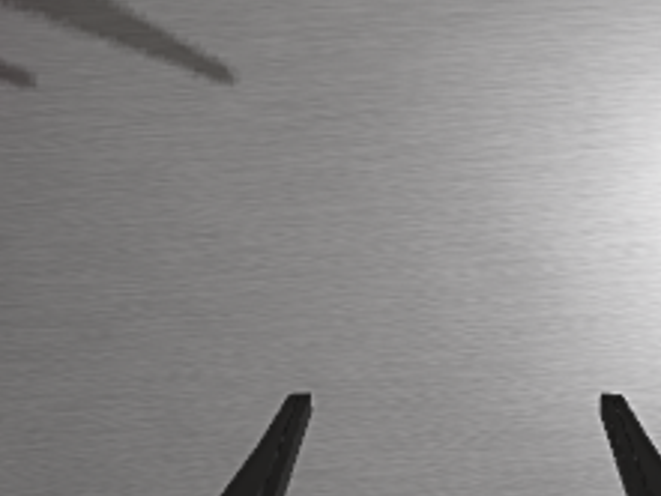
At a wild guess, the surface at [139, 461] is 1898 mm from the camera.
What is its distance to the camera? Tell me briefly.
Maybe 334 mm.
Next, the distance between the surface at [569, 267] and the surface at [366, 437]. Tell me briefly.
Straight line: 115 mm.
